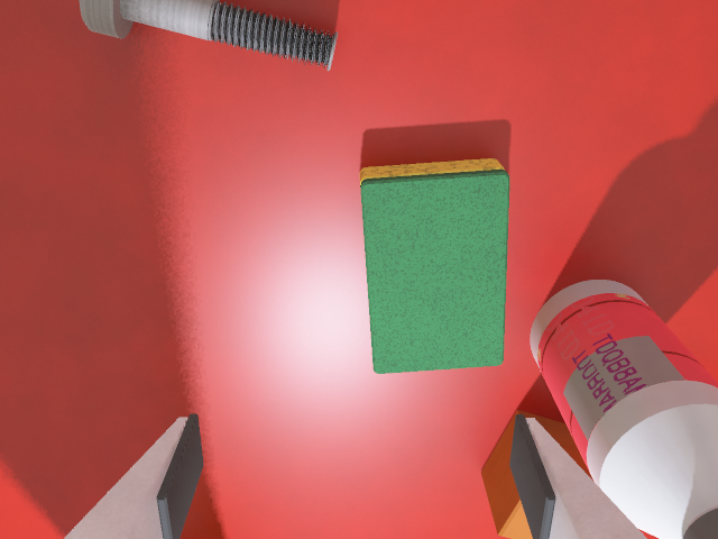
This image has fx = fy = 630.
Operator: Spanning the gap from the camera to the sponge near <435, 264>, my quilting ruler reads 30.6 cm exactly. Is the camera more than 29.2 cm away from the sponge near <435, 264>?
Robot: yes
